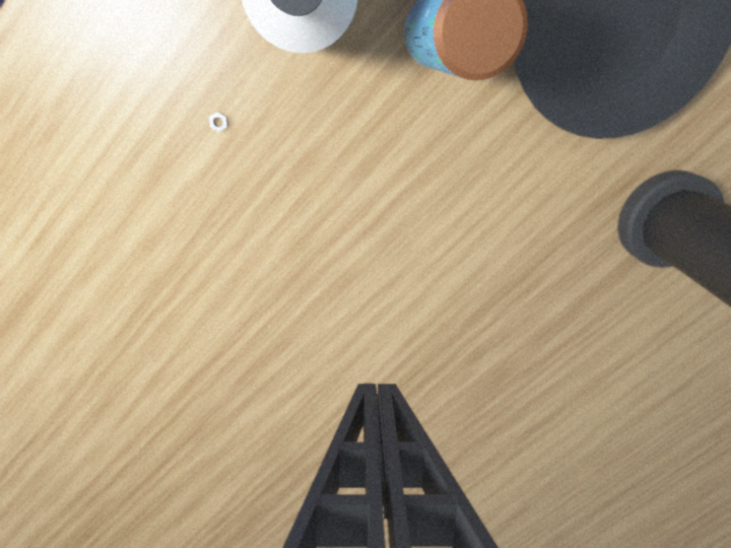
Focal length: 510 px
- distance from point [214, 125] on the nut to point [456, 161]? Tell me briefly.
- The 3D distance between point [214, 125] on the nut and point [456, 161] comes to 20.6 cm.
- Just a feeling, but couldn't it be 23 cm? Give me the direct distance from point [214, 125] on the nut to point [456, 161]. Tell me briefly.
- As the crow flies, point [214, 125] on the nut to point [456, 161] is 20.6 cm.
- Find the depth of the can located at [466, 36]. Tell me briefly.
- The z-distance from the camera to the can located at [466, 36] is 28.2 cm.
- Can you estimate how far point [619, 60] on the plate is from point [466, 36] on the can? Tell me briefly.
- Going straight from point [466, 36] on the can to point [619, 60] on the plate covers 20.7 cm.
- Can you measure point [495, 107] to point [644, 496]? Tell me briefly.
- Between point [495, 107] and point [644, 496], the distance is 53.1 cm.
